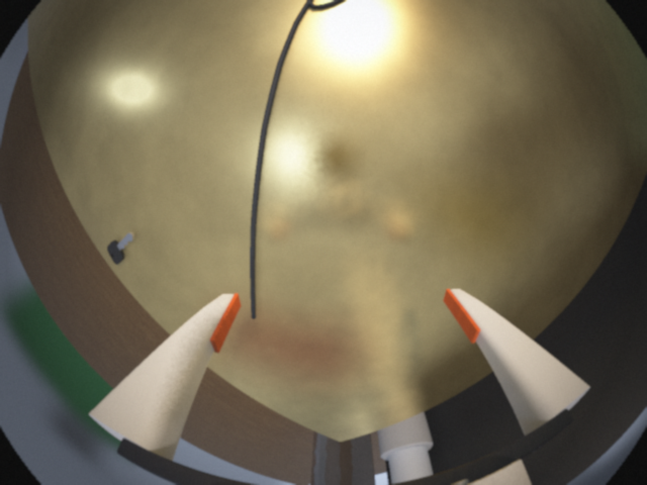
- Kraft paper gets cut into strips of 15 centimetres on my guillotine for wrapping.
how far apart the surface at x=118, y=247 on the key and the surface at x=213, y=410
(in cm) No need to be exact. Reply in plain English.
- That's roughly 259 centimetres.
